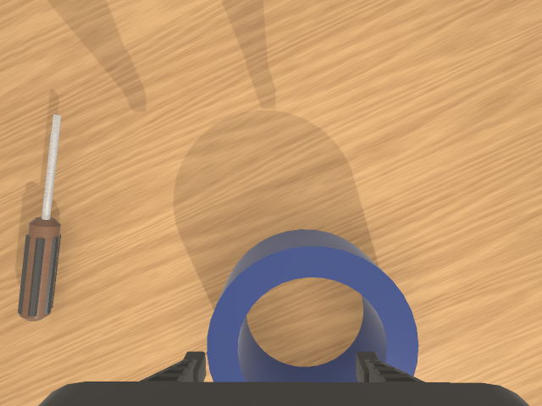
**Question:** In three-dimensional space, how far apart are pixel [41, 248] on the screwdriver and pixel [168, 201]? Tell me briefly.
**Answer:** Approximately 8 centimeters.

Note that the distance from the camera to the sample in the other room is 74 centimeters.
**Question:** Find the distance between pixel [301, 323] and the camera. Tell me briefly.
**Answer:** Estimated at 22 centimeters.

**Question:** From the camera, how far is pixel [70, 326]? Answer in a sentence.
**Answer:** It's 23 centimeters away.

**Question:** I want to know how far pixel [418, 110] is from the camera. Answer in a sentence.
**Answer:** Pixel [418, 110] sits about 21 centimeters away.

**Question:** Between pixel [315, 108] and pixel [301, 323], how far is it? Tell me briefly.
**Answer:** Roughly 14 centimeters.

